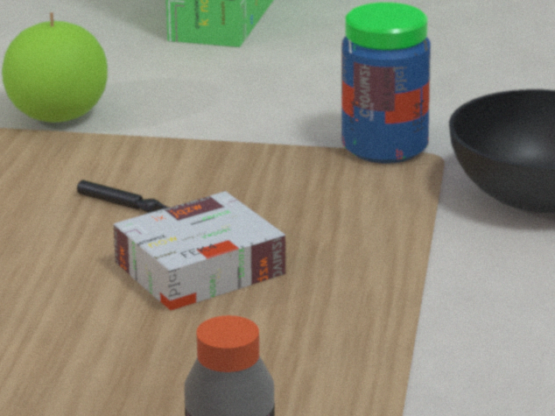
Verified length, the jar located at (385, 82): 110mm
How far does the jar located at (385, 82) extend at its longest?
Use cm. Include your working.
True size ≈ 11.0 cm (from the question)
There's nothing to calculate: the length is 11.0 cm.
